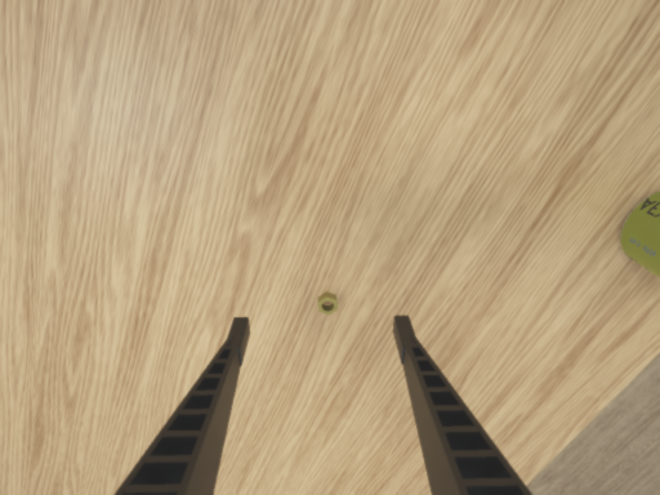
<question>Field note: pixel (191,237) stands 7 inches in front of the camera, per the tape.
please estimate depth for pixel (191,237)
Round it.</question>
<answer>7 inches</answer>
